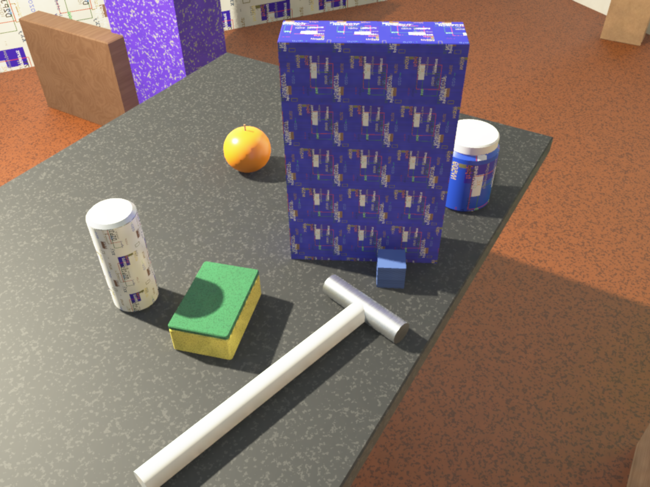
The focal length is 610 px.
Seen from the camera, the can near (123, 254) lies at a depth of 0.66 m.
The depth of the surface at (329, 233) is 0.76 m.
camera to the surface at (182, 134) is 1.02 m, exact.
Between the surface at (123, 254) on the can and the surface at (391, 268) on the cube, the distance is 0.3 m.
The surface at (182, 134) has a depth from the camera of 1.02 m.
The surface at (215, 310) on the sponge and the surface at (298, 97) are 0.24 m apart.
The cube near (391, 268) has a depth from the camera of 0.72 m.
